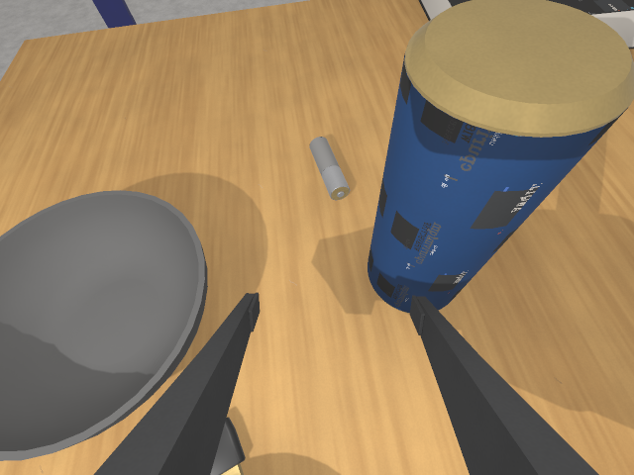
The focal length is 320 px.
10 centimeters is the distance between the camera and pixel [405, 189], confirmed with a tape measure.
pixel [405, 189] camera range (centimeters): 10
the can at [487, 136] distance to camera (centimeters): 6.9
